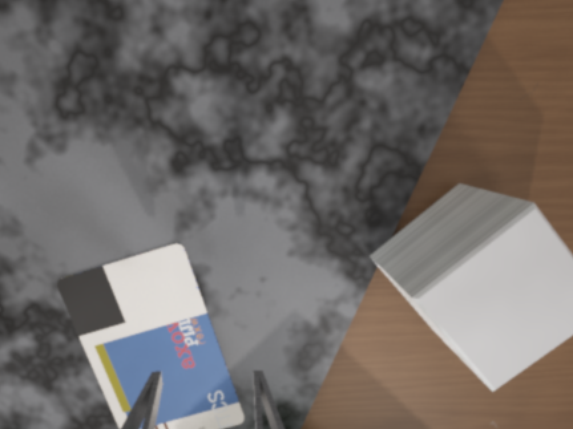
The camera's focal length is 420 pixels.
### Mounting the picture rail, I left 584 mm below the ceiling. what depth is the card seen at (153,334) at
About 168 mm.

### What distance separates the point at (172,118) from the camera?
About 152 mm.

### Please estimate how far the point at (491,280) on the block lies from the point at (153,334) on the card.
About 124 mm.

